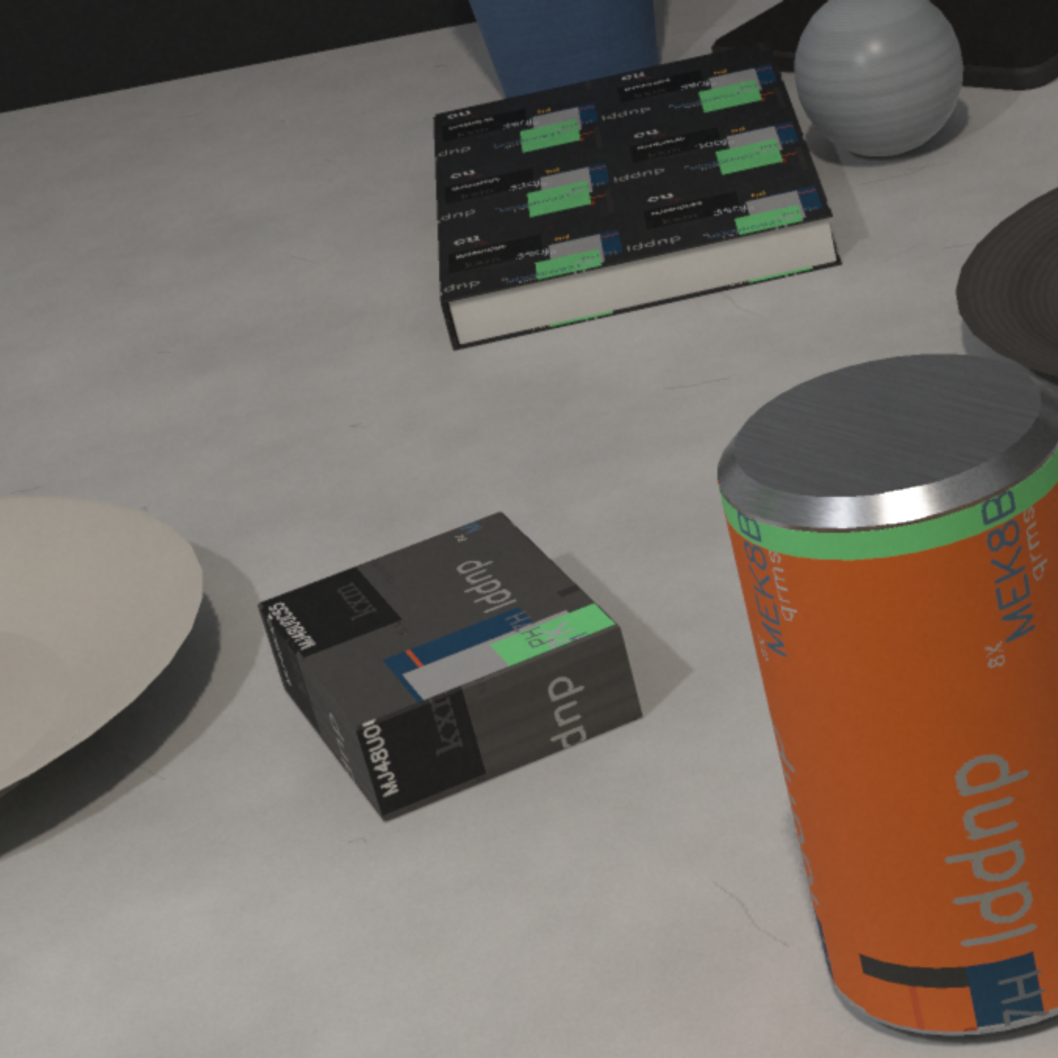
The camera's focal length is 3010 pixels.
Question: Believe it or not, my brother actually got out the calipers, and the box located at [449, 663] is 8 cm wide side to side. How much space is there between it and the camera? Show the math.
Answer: Actual size = 8.0 cm, as given
Opposite edges: (306, 718), (595, 603)
Size in pixels = √((595 − 306)² + (718 − 603)²) = 311 px
Distance = focal length × actual size / size in pixels = 3010 × 8.0 / 311 = 77.4 cm
